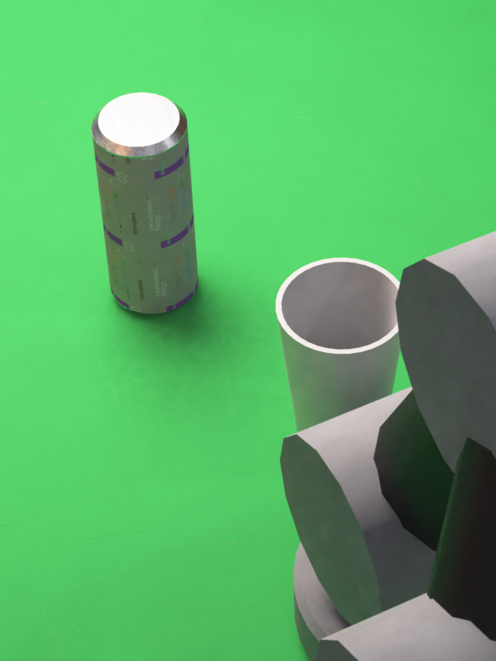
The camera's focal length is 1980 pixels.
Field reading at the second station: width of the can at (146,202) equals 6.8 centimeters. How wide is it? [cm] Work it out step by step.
Actual span ≈ 6.8 cm, as given
No estimate is needed, so the answer is 6.8 cm.
